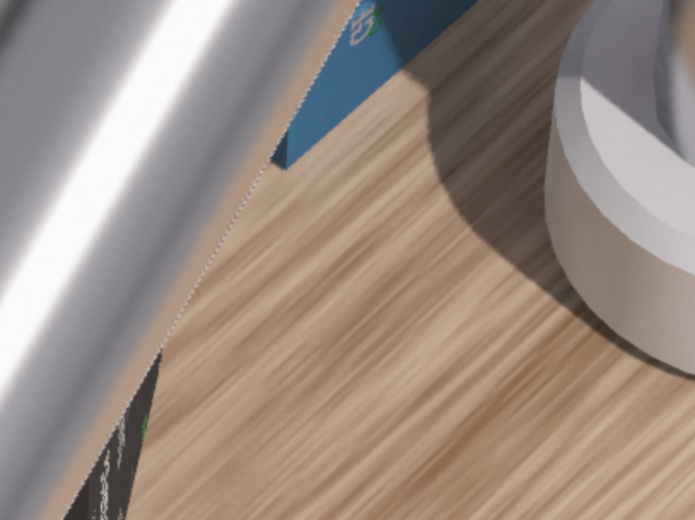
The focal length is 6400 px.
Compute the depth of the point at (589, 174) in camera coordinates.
Roughly 1067 mm.
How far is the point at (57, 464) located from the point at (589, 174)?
Roughly 325 mm.
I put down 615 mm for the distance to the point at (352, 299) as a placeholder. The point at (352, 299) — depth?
Roughly 1090 mm.
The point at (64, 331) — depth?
Roughly 748 mm.
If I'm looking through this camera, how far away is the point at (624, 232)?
Roughly 1062 mm.
